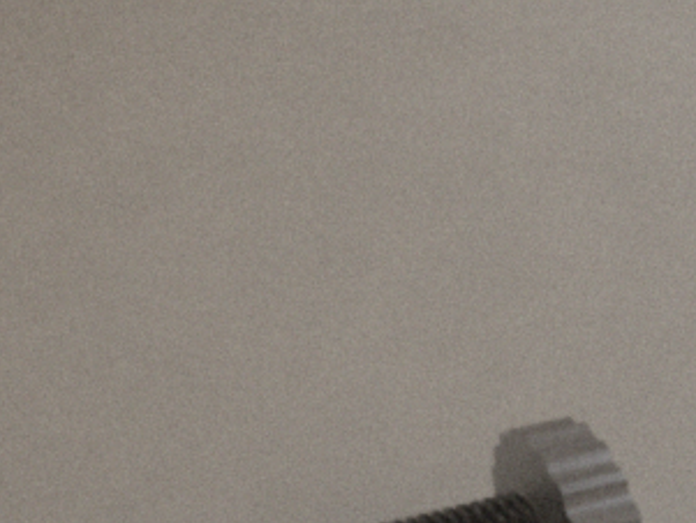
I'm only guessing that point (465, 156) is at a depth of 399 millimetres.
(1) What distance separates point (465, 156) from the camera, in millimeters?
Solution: About 361 millimetres from the camera.
